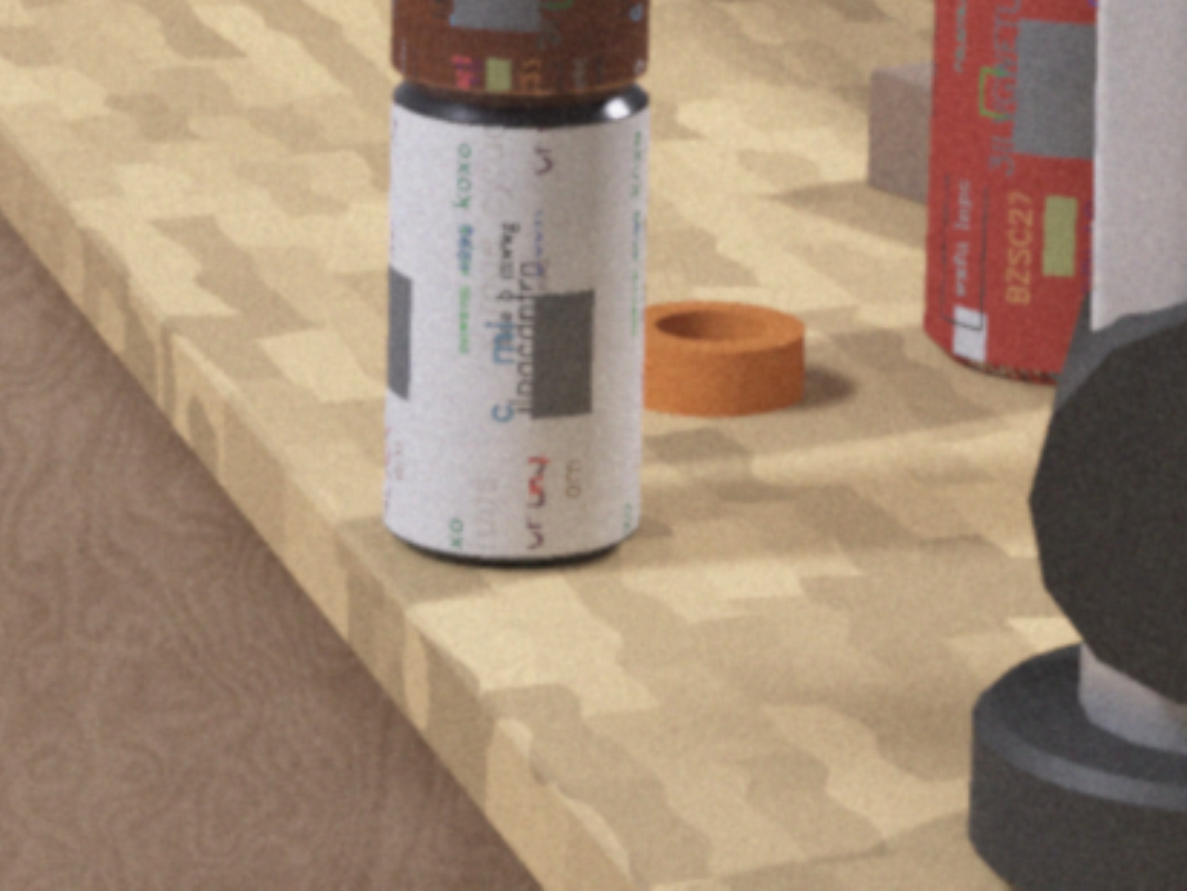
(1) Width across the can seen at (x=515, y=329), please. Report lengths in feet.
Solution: Approx. 0.2 ft
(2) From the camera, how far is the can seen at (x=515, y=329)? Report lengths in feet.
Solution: Approx. 5.1 ft
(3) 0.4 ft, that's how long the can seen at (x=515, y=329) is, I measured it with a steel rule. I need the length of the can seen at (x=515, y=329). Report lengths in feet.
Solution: 0.4 ft
